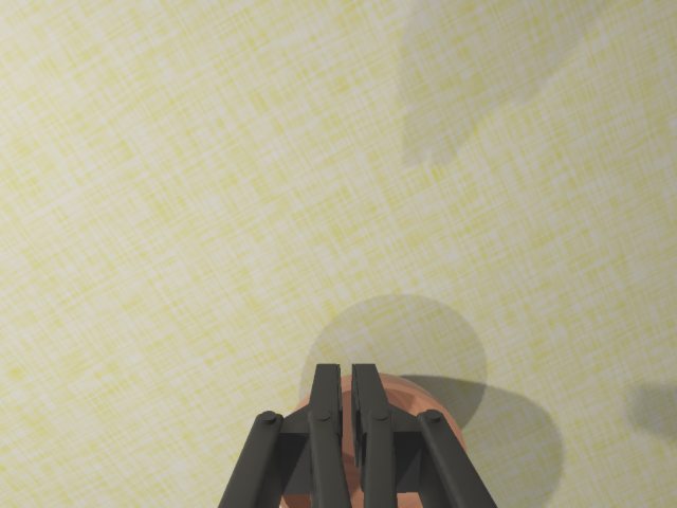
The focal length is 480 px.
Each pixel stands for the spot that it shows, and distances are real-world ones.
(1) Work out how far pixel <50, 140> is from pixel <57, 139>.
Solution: 0.004 metres.
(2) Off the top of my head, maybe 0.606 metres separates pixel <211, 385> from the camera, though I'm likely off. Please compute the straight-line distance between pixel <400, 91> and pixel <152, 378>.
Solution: 0.204 metres.
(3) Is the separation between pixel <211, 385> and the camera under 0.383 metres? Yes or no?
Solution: Yes.
